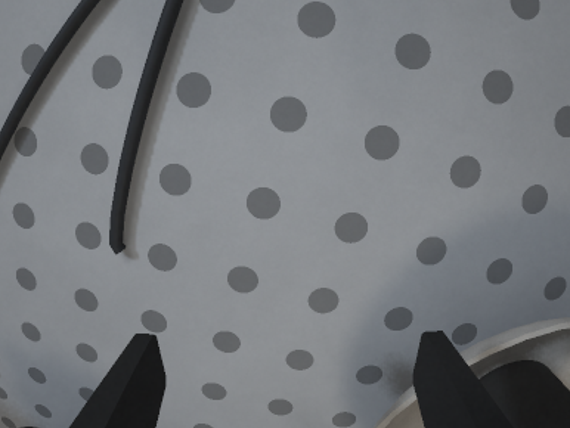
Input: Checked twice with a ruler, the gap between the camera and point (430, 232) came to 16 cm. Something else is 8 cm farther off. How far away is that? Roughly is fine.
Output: 24 cm.
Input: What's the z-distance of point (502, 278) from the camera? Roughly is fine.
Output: ~17 cm.
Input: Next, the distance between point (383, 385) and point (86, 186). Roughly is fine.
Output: ~17 cm.
